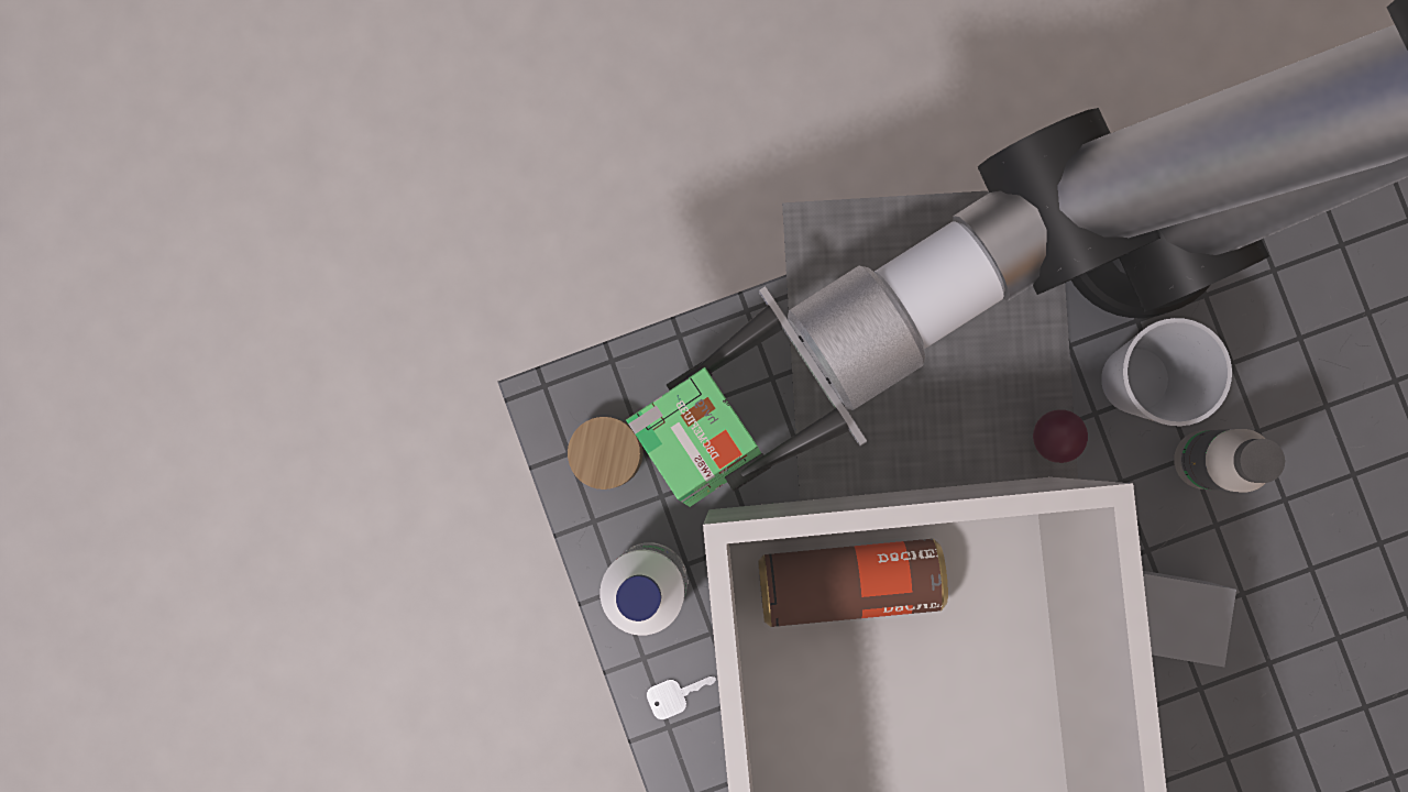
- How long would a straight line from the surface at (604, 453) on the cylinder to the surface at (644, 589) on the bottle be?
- 13.5 cm
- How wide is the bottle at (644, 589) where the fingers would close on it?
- 6.7 cm
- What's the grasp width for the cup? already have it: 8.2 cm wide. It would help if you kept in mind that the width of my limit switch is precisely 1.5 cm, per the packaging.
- 8.2 cm
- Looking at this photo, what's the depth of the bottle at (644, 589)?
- 94.5 cm
